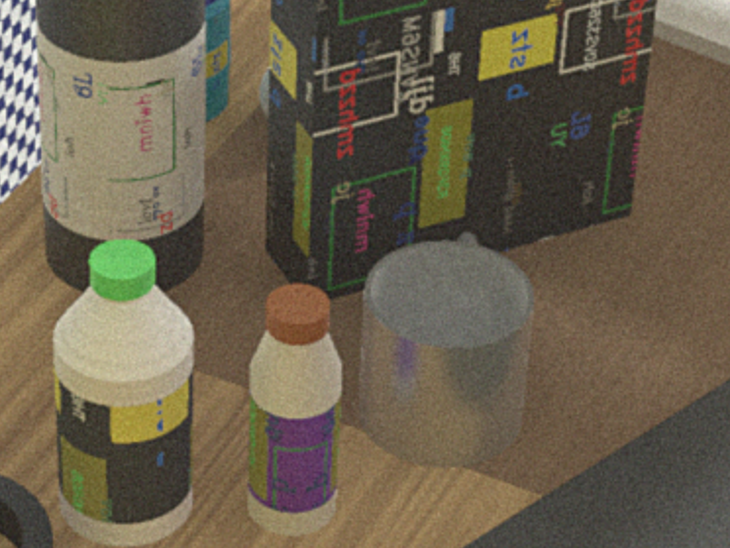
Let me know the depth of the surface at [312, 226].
4.8 ft
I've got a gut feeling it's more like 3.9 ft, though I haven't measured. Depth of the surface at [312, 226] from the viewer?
4.8 ft
